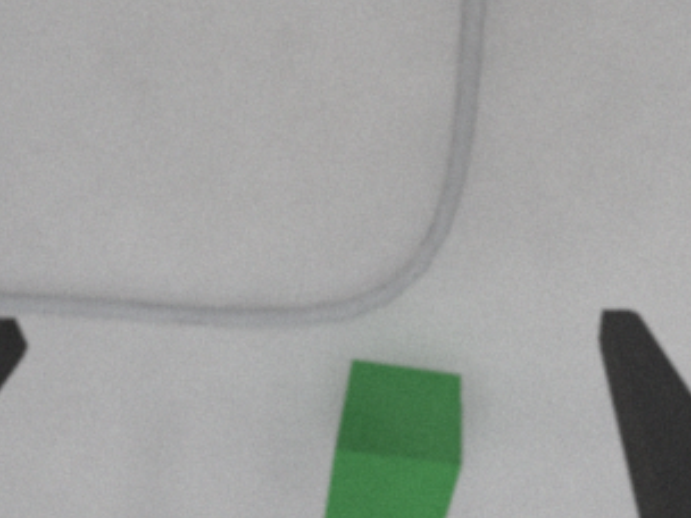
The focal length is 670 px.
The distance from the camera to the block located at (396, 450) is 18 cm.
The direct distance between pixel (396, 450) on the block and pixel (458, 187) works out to 7.1 cm.
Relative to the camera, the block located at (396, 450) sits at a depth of 18 cm.
